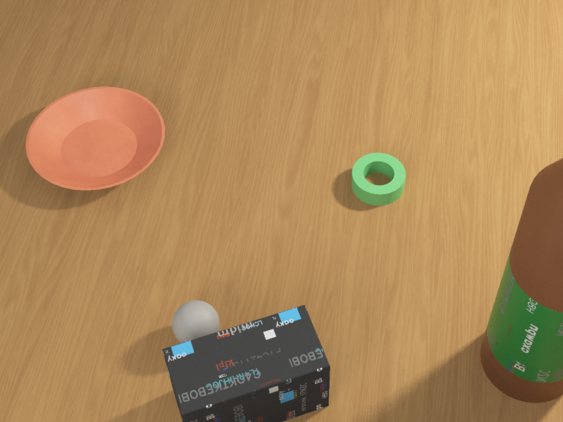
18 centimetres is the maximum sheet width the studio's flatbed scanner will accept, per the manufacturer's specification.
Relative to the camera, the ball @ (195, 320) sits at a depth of 82 centimetres.
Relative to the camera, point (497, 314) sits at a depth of 76 centimetres.
